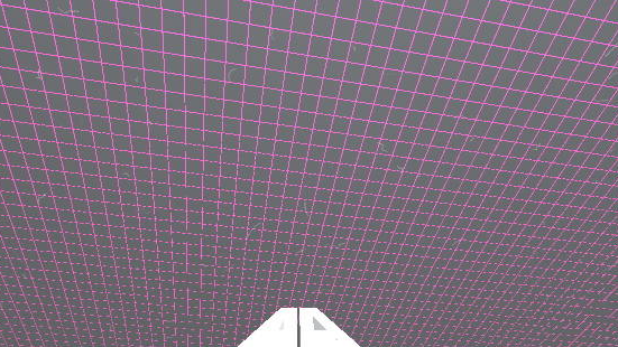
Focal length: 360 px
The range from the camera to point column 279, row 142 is 253 mm.
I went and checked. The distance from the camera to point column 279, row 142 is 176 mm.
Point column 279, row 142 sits 176 mm from the camera.
